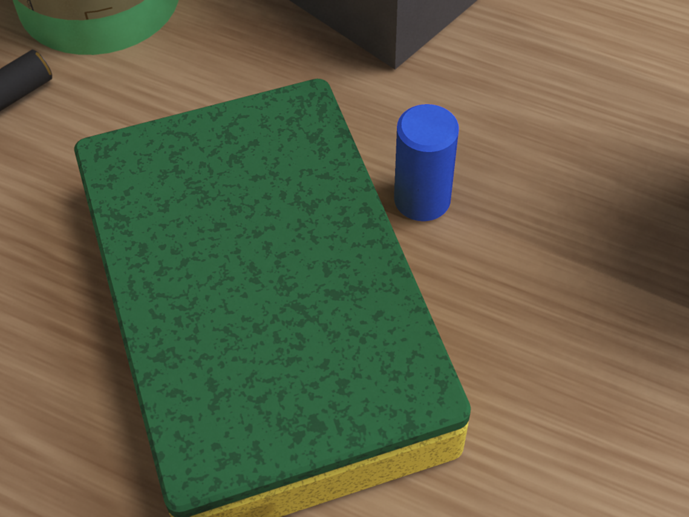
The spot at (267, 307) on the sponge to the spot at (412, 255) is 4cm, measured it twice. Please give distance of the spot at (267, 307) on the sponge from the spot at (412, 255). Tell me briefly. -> I get 4cm.
